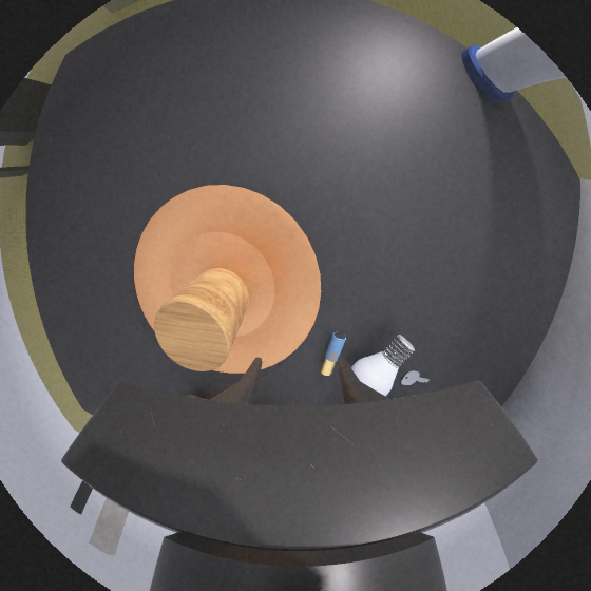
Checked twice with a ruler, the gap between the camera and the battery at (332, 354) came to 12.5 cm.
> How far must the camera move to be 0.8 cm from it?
11.7 cm
